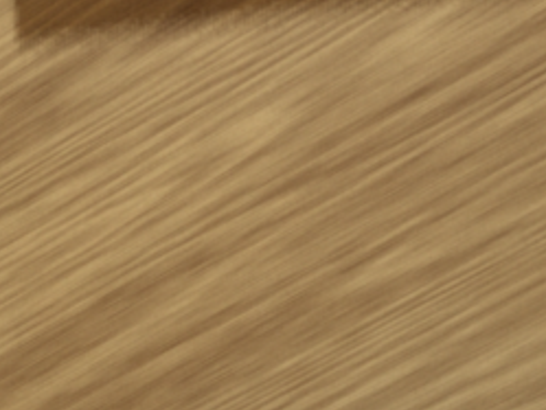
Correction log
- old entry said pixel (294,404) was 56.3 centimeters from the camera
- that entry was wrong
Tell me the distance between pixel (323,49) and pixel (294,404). 7.8 centimeters
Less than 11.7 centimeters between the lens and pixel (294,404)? nope
